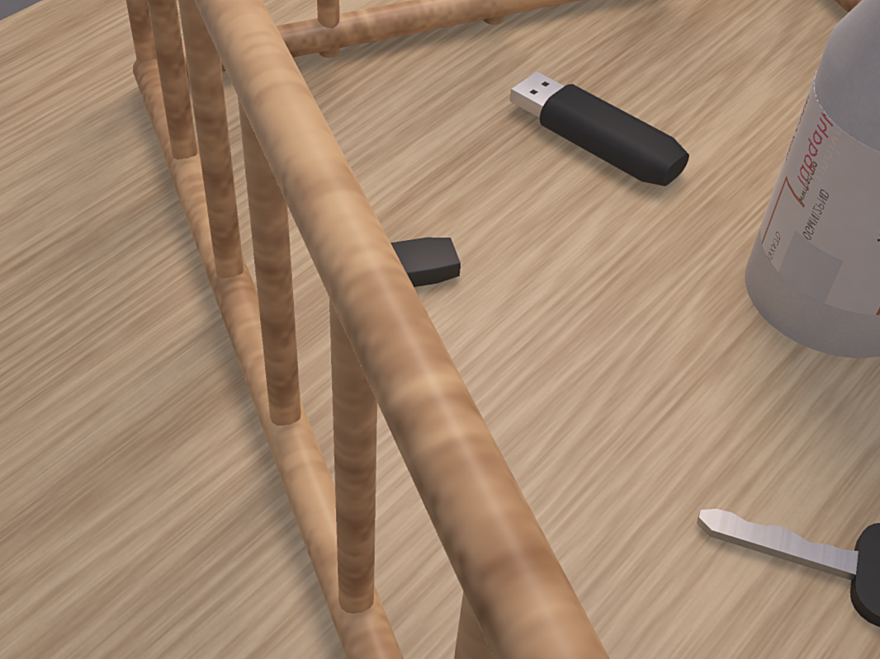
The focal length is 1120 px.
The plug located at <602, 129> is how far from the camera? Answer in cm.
~30.3 cm.

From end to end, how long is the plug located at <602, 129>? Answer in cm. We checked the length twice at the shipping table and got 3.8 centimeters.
3.8 cm.

